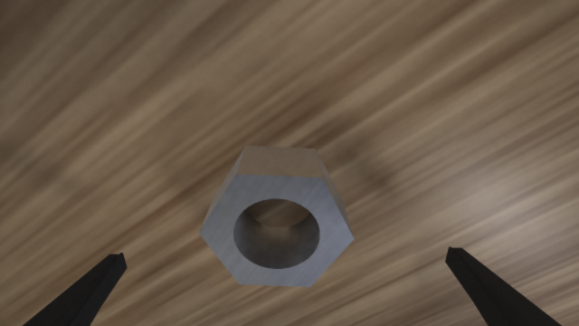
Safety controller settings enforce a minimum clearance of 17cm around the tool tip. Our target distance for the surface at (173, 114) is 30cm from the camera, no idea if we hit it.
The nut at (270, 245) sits 10cm from the camera.
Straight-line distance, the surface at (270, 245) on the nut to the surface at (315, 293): 3.9cm.
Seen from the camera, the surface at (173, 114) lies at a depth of 9.2cm.
